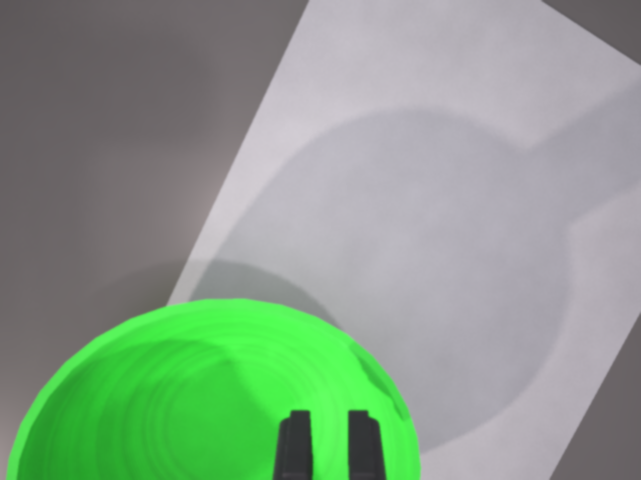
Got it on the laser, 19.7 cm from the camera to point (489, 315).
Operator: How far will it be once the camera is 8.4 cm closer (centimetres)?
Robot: 11.3 cm
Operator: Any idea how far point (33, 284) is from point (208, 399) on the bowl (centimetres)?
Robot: approximately 8.8 cm
